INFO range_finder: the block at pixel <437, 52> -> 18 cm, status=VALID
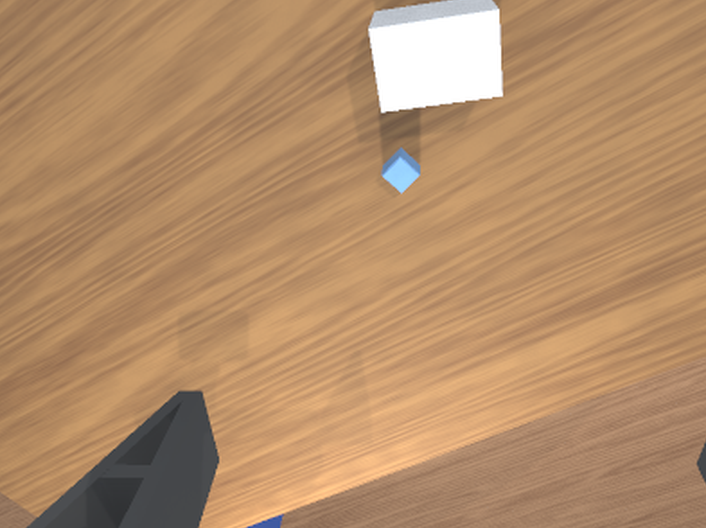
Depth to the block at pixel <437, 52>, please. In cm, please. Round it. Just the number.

18

